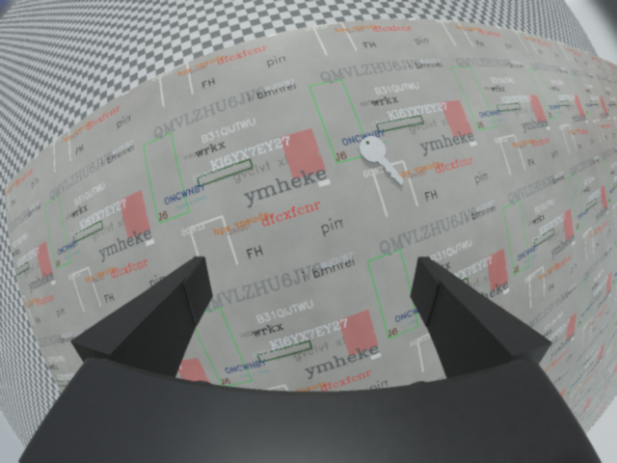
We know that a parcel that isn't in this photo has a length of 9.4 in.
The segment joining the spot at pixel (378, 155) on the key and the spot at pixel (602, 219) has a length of 19 in.
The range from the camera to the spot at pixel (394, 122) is 9 in.
